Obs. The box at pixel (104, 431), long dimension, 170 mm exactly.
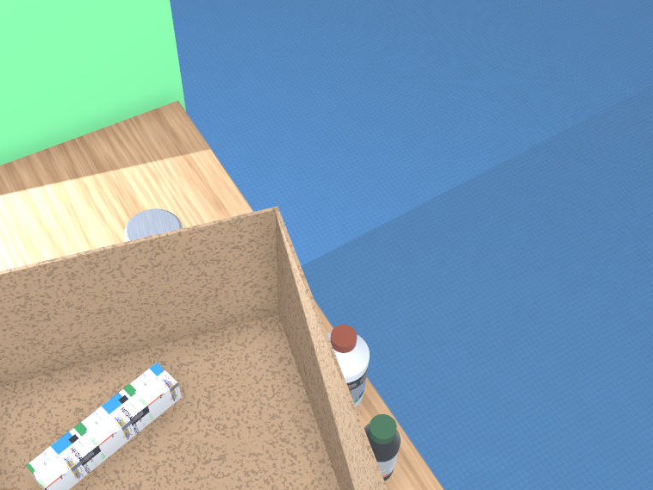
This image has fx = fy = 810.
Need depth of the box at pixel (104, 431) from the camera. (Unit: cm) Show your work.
True size = 17.0 cm (from the question)
Edge pixels: (39, 483), (170, 376)
Size in the image = √((170 − 39)² + (483 − 376)²) = 169 px
Distance from the camera = focal length × true size ÷ size in the image = 810 × 17.0 ÷ 169 = 81.5 cm
